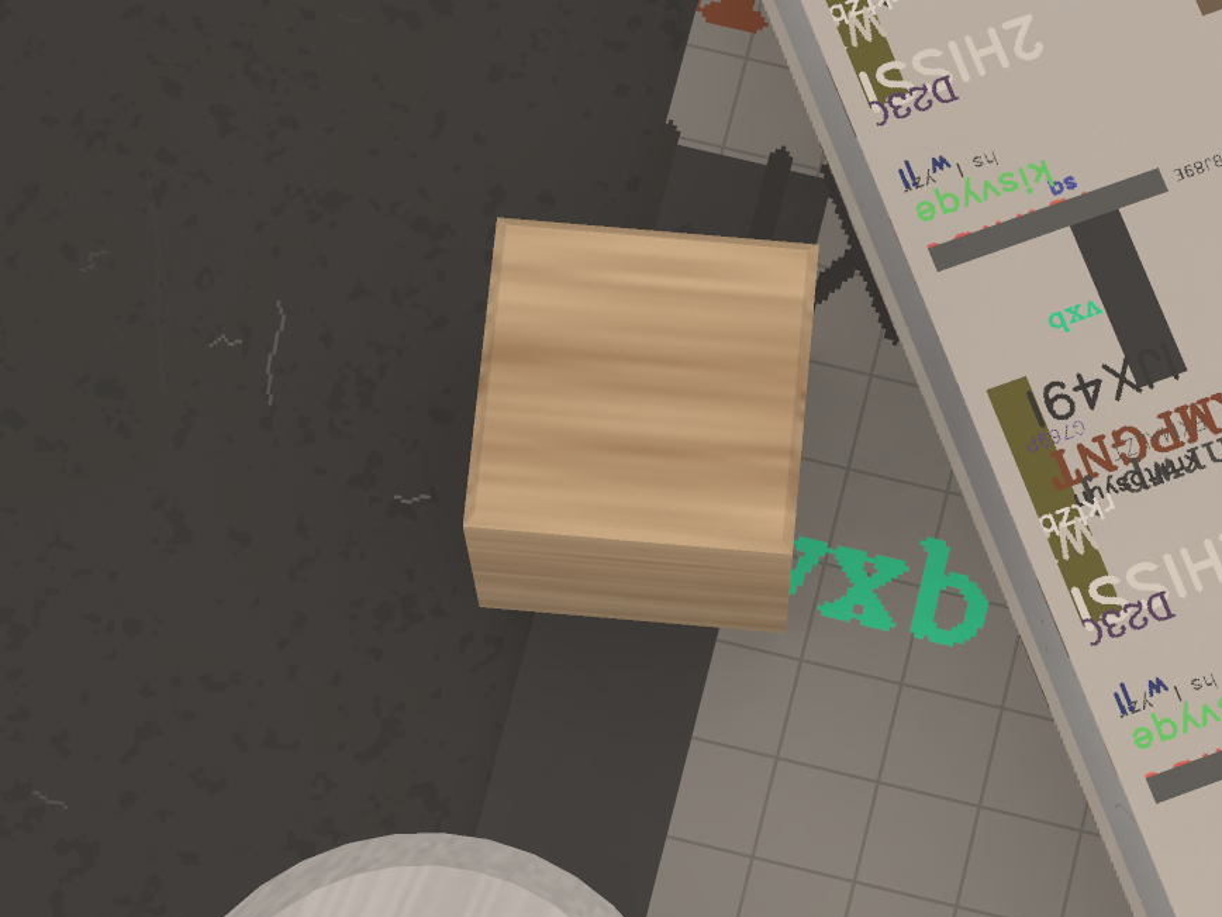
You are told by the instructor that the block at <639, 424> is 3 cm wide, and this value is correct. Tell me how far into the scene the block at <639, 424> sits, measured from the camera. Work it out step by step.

Physical size = 3.0 cm (given)
Edges: (477, 411), (801, 438)
Size in pixels = √((801 − 477)² + (438 − 411)²) = 325 px
Focal length ≈ 3820 px
Depth = focal length × physical size / size in pixels = 3820 × 3.0 / 325 = 35.3 cm
